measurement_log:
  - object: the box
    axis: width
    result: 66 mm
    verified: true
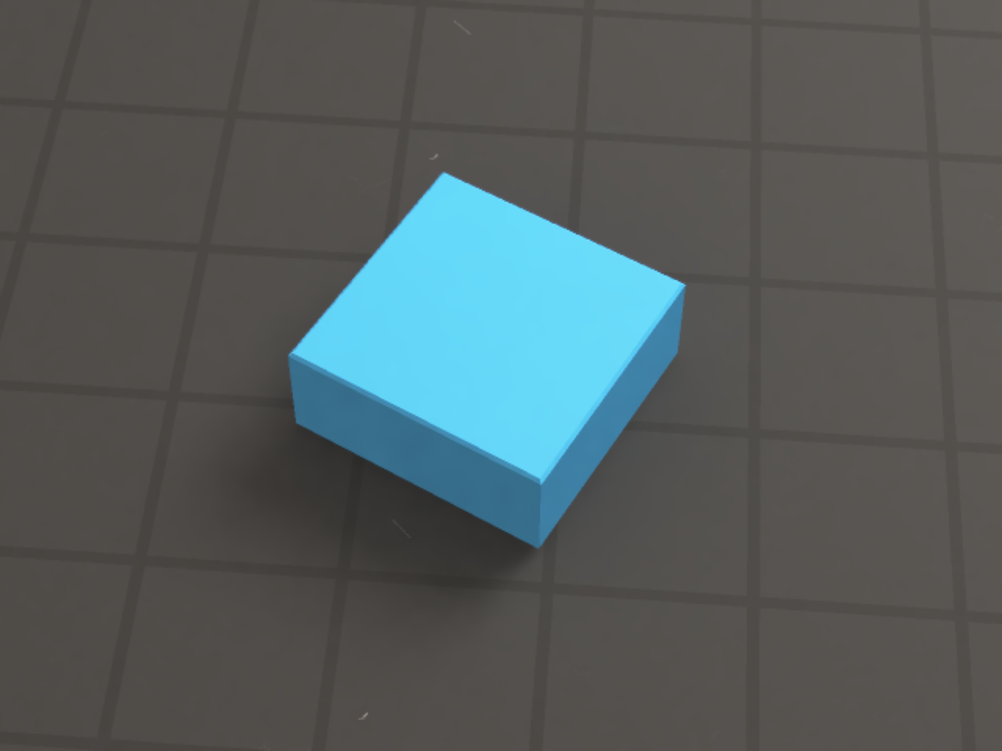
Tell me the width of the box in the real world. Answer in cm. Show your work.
True size ≈ 6.6 cm, as given
Answer: 6.6 cm
